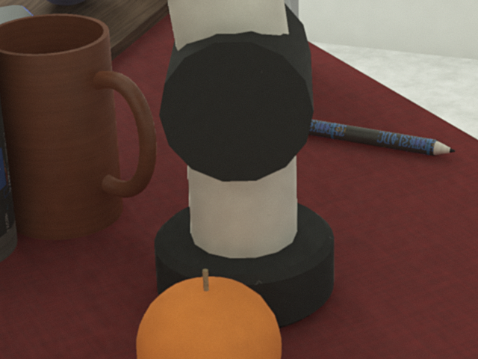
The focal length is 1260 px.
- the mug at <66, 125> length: 13 cm
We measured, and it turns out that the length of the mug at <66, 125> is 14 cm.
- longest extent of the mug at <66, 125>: 14 cm
